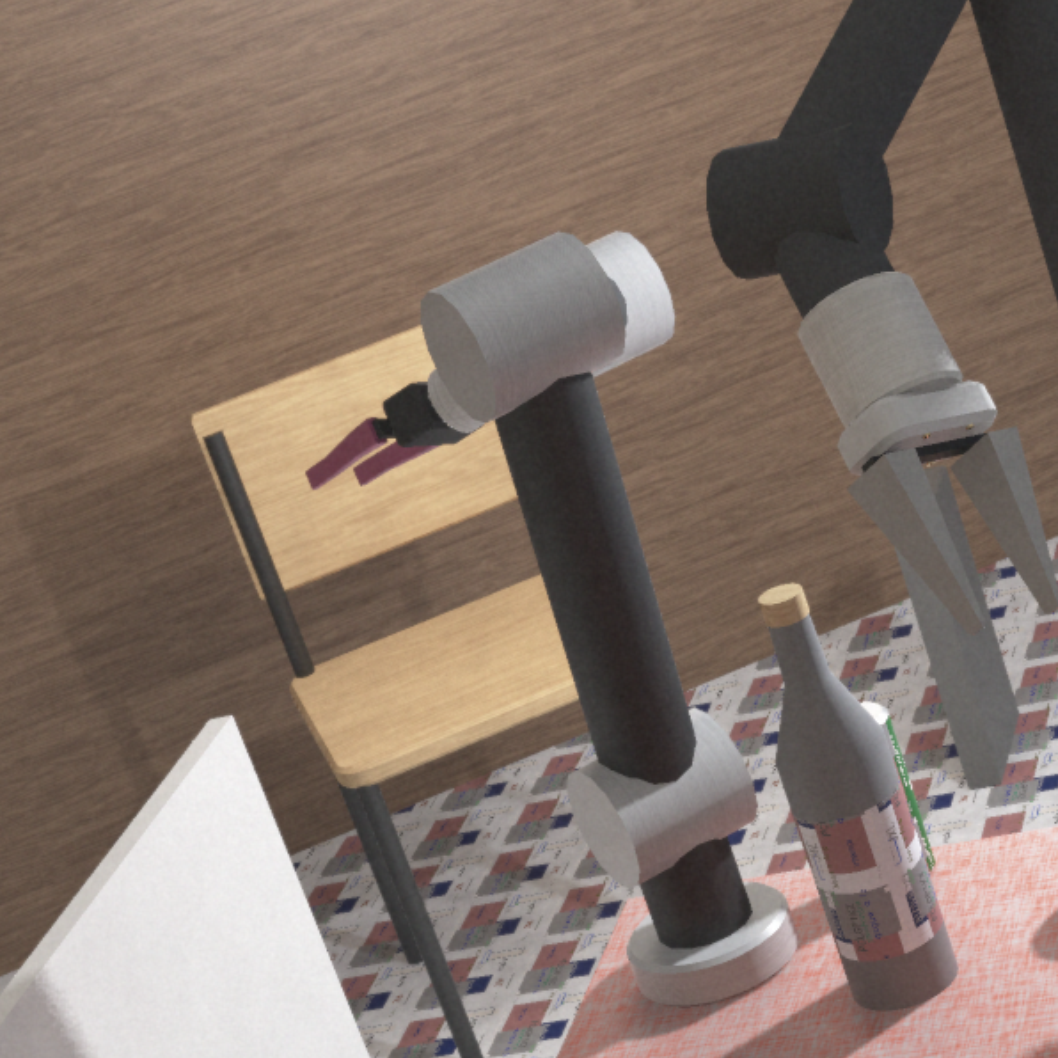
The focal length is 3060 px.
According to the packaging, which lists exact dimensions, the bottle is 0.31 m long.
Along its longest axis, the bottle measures 0.31 m.
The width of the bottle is 0.08 m.
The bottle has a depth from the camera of 2.05 m.
